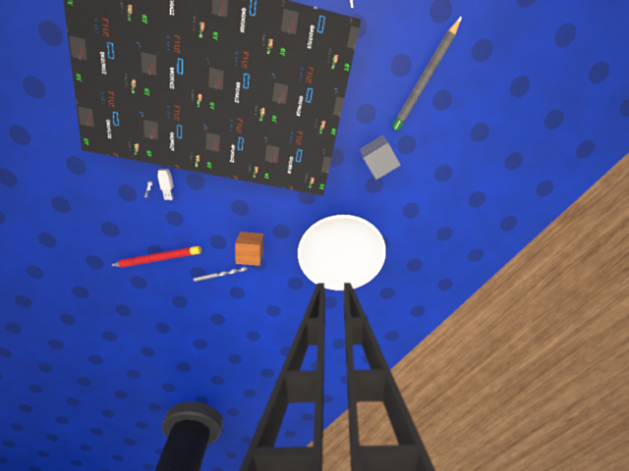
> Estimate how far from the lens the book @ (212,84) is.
32 cm
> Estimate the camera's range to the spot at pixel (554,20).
30.3 cm
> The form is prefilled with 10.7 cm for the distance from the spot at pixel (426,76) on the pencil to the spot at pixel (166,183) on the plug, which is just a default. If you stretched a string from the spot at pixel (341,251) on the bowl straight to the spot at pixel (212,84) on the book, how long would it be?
22.2 cm
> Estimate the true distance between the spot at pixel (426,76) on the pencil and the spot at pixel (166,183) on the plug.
28.2 cm
